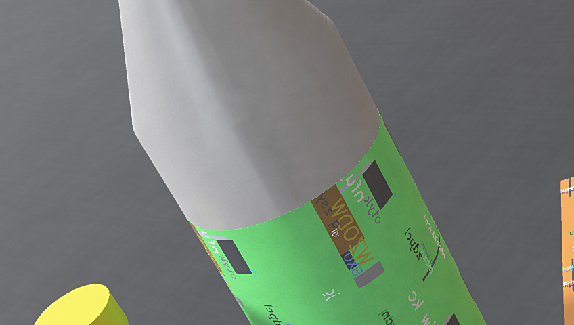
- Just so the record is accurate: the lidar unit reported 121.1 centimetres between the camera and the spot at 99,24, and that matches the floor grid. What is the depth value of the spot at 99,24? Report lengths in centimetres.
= 121.1
